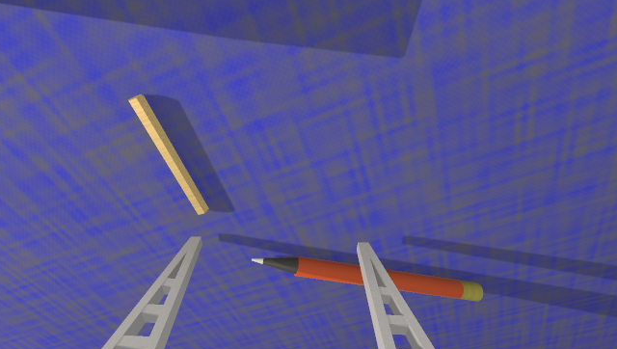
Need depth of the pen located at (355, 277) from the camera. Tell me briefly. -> 0.146 m, roughly.
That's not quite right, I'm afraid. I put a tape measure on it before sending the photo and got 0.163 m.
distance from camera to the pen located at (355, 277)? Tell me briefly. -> Based on your figure, 0.163 m.
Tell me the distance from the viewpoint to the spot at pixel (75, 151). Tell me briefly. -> The camera is 0.12 m from the spot at pixel (75, 151).
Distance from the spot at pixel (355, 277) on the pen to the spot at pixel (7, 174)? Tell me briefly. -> I get 0.176 m.
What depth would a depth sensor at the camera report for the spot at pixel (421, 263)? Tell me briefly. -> The camera is 0.177 m from the spot at pixel (421, 263).
